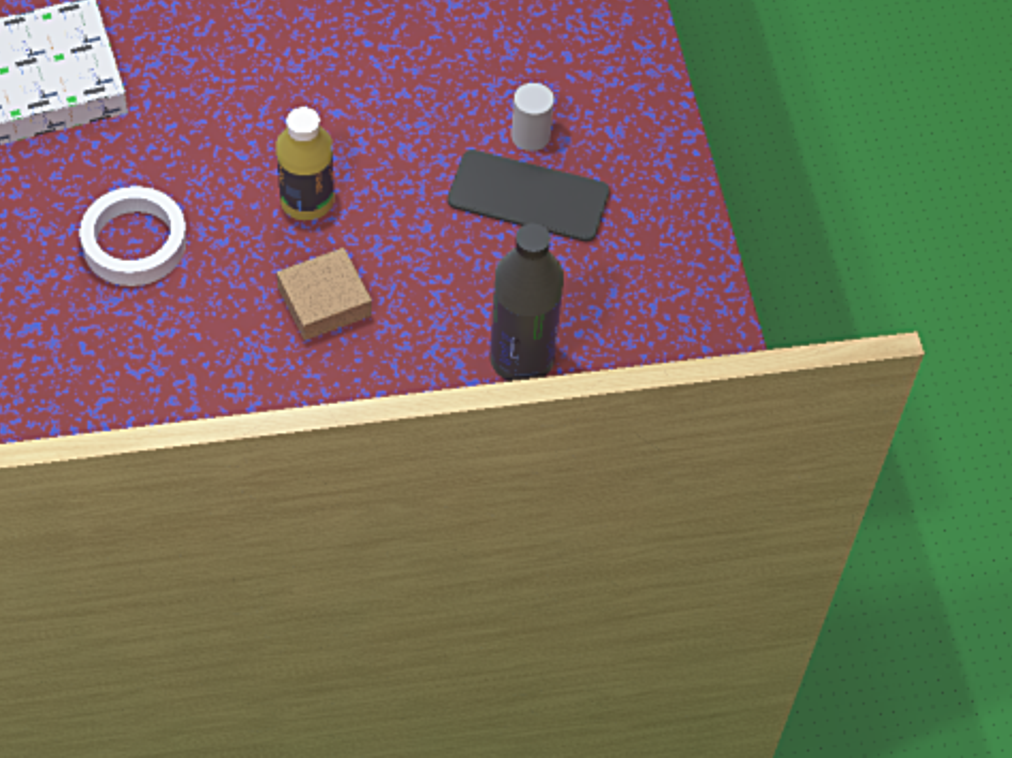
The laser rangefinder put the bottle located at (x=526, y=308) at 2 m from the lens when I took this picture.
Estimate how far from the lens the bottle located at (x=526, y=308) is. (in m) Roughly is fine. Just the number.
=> 2
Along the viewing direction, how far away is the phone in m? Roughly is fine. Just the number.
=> 2.2
